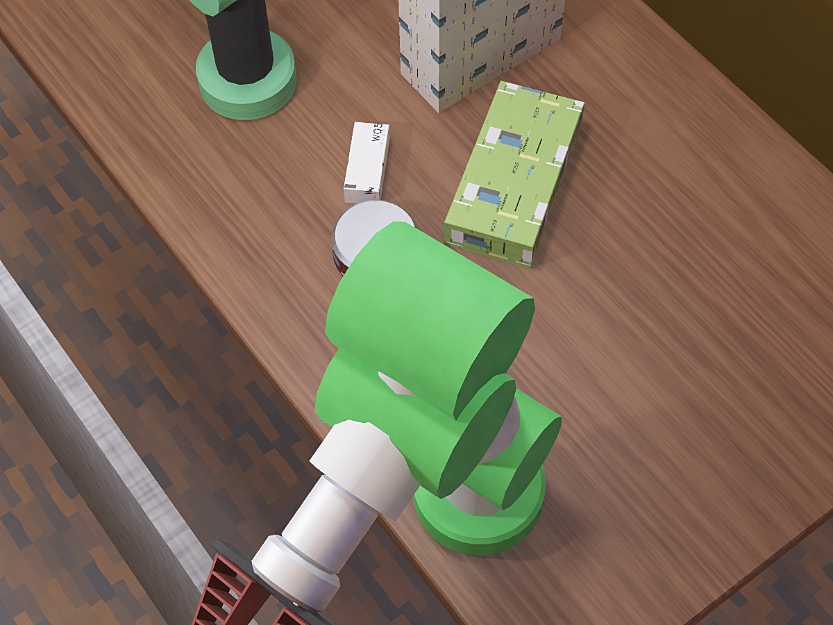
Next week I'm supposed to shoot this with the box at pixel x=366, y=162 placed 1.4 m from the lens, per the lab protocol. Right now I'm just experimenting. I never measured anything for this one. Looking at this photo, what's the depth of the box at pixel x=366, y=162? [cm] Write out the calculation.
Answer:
True span ≈ 3.8 cm
Endpoints: (348, 160), (385, 166)
Apparent span = √((385 − 348)² + (166 − 160)²) = 37 px
Focal length ≈ 1410 px
Depth = focal length × true span ÷ apparent span = 1410 × 3.8 ÷ 37 = 144.8 cm
